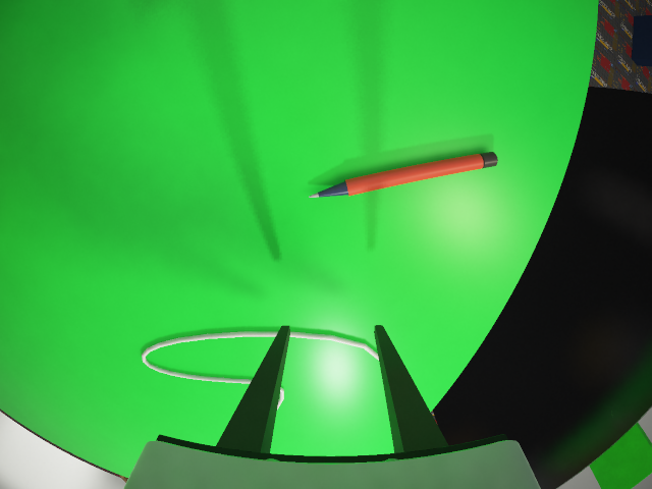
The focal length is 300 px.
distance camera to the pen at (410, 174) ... 13.9 cm.
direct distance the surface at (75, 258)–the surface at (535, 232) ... 31.8 cm.
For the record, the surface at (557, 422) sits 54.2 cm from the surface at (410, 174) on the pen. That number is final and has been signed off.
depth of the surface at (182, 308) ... 17.7 cm.
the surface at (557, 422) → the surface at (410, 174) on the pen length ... 54.2 cm.
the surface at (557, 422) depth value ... 34 cm.
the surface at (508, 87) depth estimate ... 12.6 cm.
